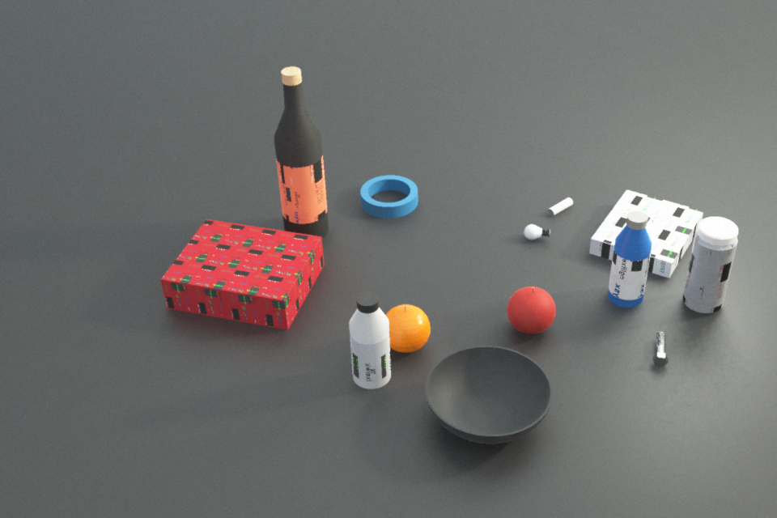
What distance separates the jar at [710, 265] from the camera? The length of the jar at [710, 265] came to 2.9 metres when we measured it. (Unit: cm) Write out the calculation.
2.9 metres can't be right, so I'll go by the picture.
Actual size ≈ 15.0 cm
Opposite edges: (701, 313), (720, 217)
Size in pixels = √((720 - 701)² + (313 - 217)²) = 98 px
Focal length ≈ 980 px
Depth = focal length · actual size / size in pixels = 980 · 15.0 / 98 = 150.0 cm
